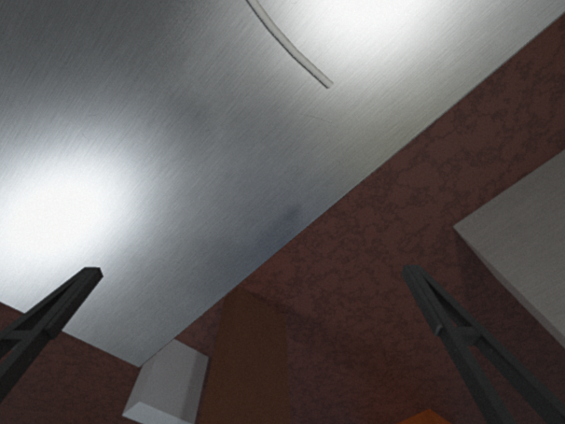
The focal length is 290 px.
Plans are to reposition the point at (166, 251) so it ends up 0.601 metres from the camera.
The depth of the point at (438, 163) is 1.199 metres.
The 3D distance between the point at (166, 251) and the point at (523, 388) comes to 0.22 metres.
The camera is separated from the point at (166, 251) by 0.231 metres.
